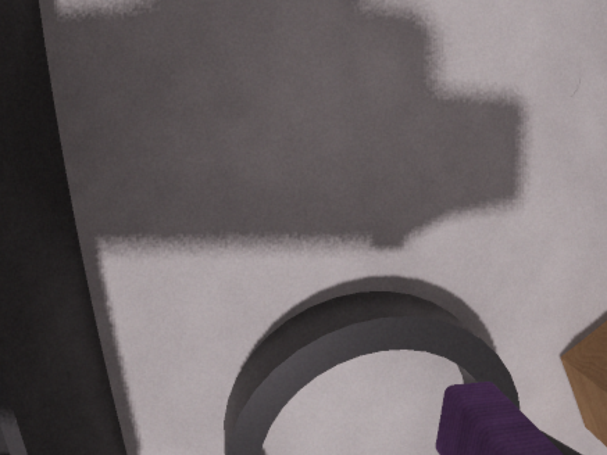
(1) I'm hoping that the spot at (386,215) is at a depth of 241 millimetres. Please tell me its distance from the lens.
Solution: approx. 175 millimetres
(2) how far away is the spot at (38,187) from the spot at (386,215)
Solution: approx. 101 millimetres
